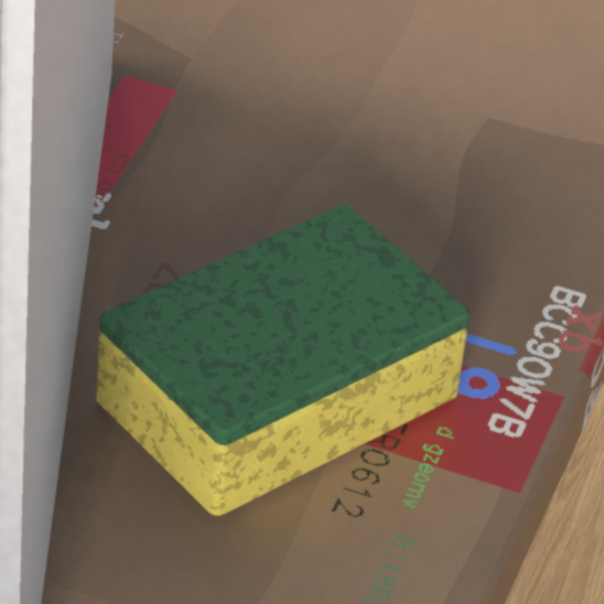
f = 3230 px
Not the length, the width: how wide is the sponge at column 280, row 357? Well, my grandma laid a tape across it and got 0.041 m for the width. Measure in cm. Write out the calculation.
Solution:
Physical size ≈ 4.1 cm (from the question)
There's nothing to calculate: the width is 4.1 cm.
